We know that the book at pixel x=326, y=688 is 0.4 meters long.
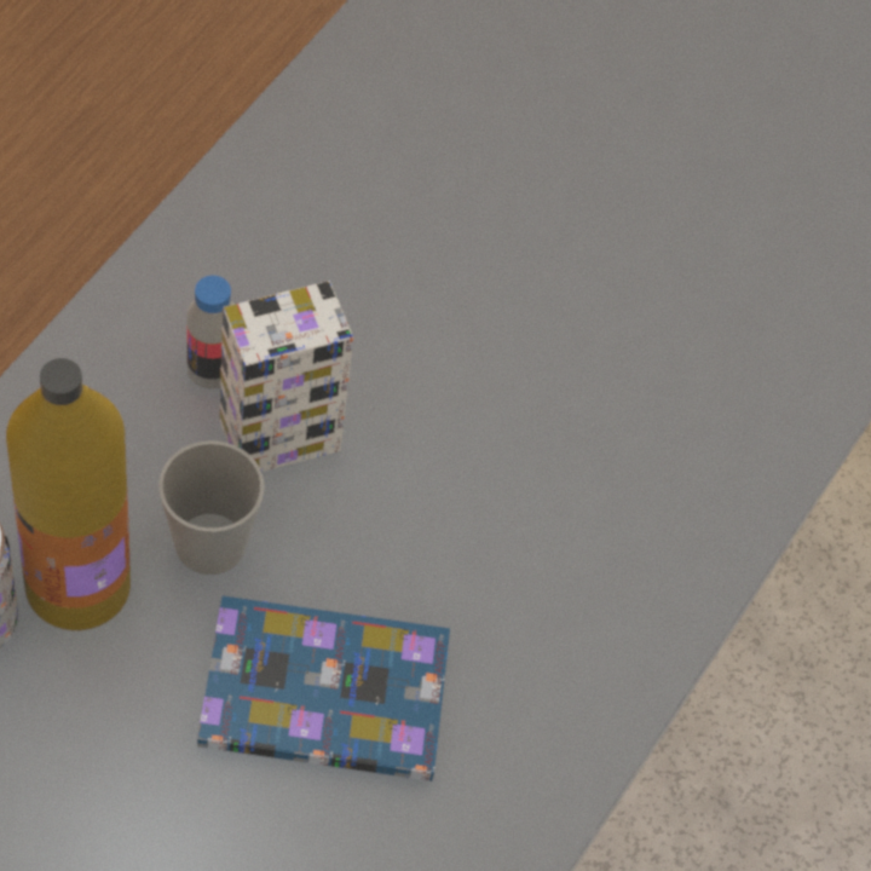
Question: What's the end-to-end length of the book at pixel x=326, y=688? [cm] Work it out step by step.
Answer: True span = 40.0 cm (as stated)
There's nothing to calculate: the length is 40.0 cm.
